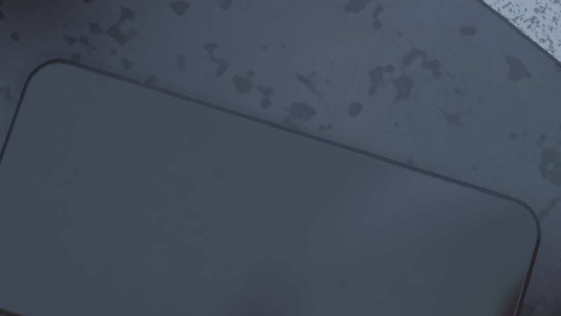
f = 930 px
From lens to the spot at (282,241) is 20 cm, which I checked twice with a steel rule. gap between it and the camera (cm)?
20 cm.
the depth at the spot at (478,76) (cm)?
21 cm.
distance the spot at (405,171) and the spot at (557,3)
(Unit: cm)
71.3 cm.
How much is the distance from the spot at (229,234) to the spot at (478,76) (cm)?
6.7 cm.
